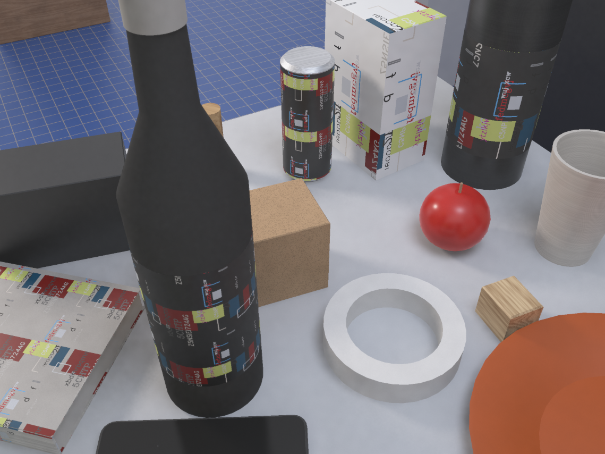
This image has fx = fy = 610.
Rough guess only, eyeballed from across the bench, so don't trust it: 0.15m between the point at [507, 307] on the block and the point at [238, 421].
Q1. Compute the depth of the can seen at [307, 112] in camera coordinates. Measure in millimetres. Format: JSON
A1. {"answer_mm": 599}

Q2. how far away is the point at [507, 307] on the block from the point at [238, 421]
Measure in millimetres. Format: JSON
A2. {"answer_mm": 226}

